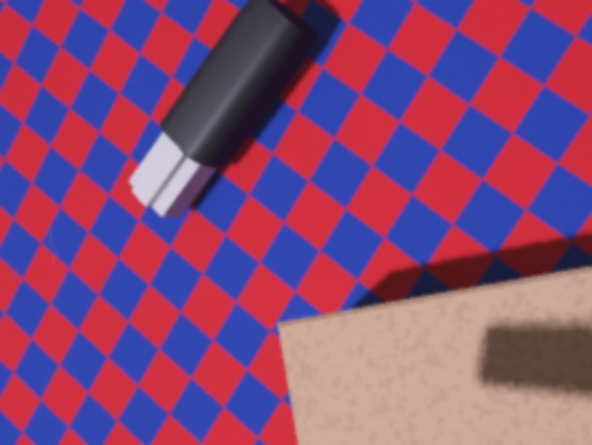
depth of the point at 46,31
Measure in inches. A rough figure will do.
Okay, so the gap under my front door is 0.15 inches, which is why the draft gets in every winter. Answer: Along the camera's viewing axis, the point at 46,31 is 9 inches out.
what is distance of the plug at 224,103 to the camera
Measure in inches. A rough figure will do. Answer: The depth of the plug at 224,103 is 7 inches.
